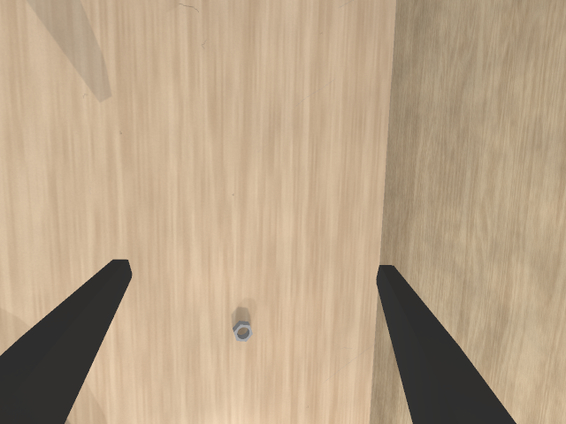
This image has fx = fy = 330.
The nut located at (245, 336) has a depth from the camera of 0.186 m.
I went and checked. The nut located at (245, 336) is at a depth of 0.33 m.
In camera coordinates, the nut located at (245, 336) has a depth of 0.33 m.
